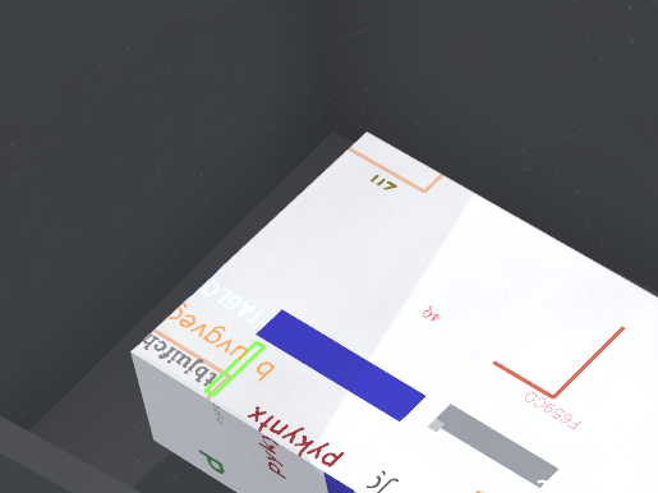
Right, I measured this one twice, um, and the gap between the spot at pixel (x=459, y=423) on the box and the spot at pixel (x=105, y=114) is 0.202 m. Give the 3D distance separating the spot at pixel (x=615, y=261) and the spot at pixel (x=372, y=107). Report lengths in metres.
I get 0.106 m.
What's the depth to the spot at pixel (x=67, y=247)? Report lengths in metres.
That's 1.576 m.
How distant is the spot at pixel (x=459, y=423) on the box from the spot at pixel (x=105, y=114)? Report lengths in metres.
Straight line: 0.202 m.
